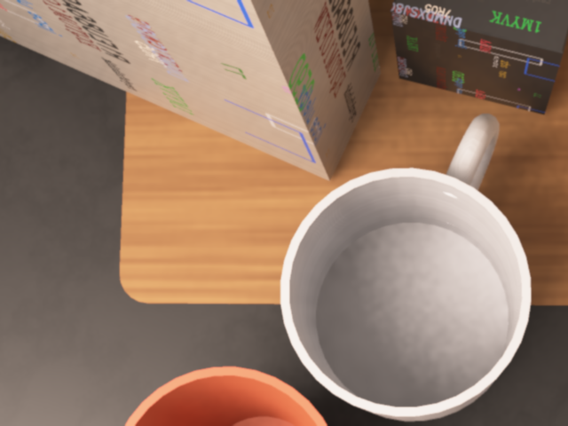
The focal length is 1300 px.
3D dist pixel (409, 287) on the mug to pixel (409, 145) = 6 cm
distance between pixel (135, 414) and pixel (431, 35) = 18 cm
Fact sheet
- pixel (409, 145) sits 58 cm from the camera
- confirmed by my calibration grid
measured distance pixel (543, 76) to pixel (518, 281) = 9 cm
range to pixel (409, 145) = 58 cm
